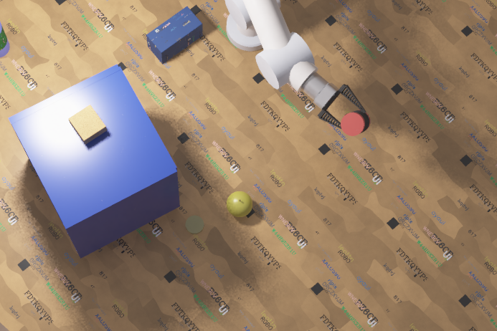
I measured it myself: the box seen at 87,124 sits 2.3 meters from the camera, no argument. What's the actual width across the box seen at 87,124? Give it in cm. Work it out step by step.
Distance from the camera ≈ 230.0 cm (from the question)
Endpoints: (76, 132), (98, 117)
Size in pixels = √((98 - 76)² + (132 - 117)²) = 27 px
Focal length ≈ 1080 px
Physical size = distance from the camera × size in pixels / focal length = 230.0 × 27 / 1080 = 5.8 cm
